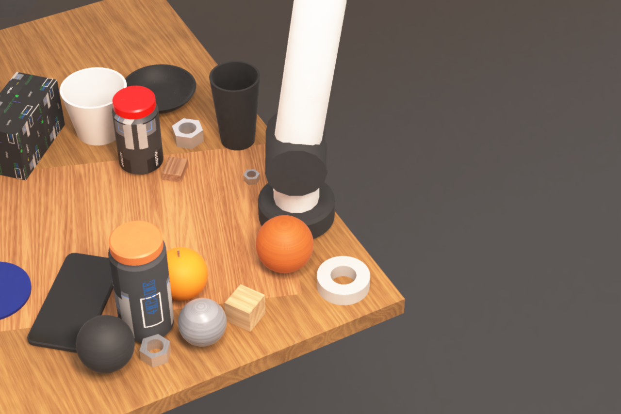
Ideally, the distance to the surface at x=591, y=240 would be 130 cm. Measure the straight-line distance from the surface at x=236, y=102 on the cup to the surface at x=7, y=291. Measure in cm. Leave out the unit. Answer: 39
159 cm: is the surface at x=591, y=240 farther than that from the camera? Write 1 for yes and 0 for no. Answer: 1
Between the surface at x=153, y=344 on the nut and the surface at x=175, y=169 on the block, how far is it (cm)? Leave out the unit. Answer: 30
